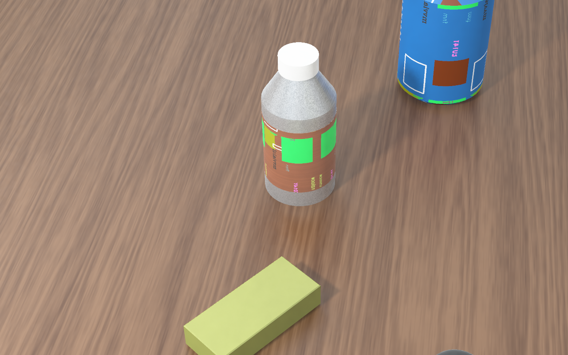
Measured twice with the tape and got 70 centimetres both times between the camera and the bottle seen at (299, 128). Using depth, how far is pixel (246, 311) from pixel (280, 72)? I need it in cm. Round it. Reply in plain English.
It comes to 17 centimetres.

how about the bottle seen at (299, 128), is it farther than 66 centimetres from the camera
yes

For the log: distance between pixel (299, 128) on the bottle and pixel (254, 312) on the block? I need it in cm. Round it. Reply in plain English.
It comes to 13 centimetres.

